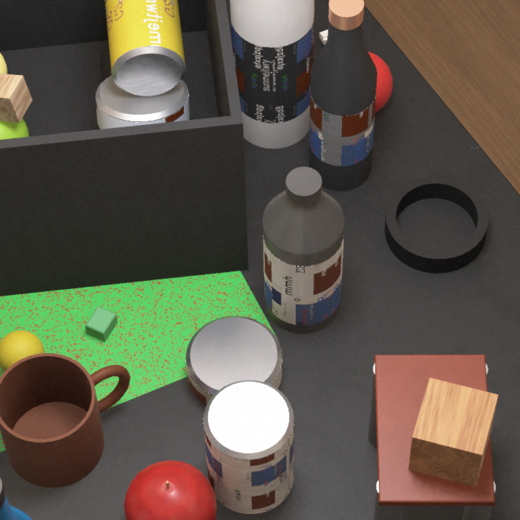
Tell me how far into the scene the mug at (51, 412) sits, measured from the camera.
1.6 m or so.
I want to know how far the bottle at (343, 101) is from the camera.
About 1.61 m.
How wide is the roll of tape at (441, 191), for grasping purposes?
That'd be about 0.09 m.
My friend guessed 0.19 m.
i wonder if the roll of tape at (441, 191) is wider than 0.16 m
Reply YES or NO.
NO
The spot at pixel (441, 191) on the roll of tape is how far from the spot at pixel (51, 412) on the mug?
Roughly 0.42 m.
